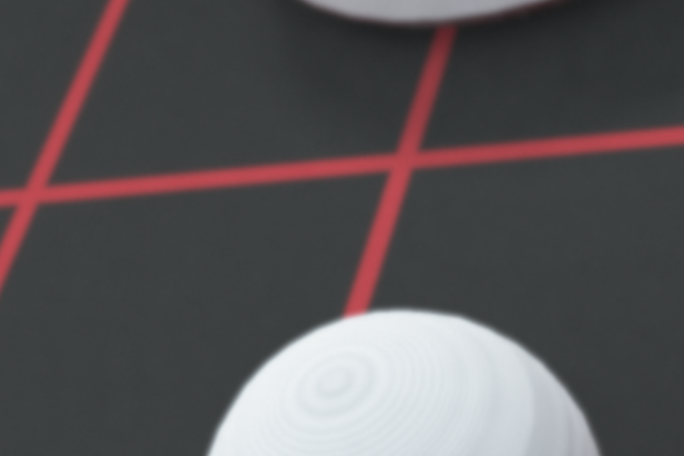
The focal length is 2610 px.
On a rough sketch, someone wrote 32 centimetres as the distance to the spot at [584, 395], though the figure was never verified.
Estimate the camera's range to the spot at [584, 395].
about 30.7 centimetres
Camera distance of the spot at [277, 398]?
about 26.3 centimetres
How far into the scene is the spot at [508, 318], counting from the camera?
about 32.1 centimetres
